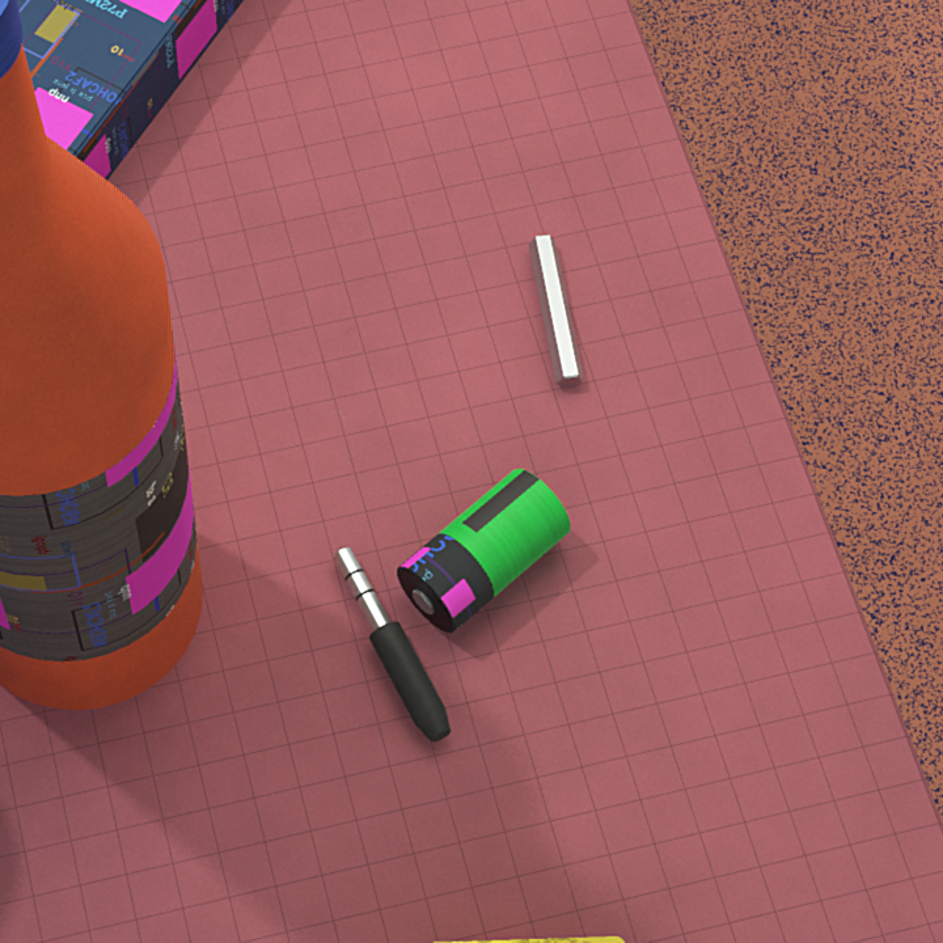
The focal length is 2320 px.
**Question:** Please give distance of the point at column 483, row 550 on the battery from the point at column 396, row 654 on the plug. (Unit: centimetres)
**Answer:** 4.1 centimeters.

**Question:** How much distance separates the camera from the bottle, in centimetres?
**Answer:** 53 centimeters.

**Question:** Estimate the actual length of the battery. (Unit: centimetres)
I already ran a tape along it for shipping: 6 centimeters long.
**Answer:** 6 centimeters.

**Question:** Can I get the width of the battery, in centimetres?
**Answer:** 2.8 centimeters.

